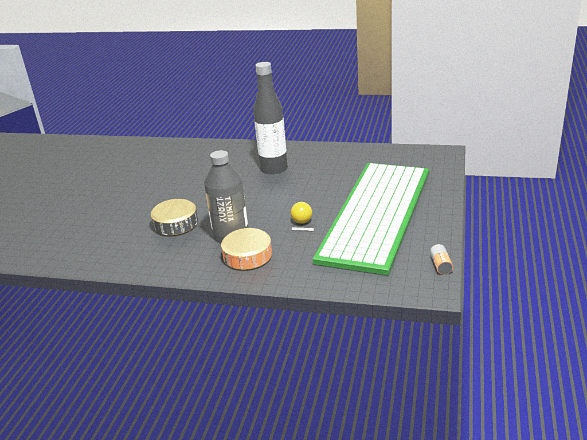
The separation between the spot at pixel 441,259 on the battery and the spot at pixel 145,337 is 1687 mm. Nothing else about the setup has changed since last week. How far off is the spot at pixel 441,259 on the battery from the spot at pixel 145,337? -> 1687 mm.
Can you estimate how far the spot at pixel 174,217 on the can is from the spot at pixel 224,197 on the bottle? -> 139 mm.
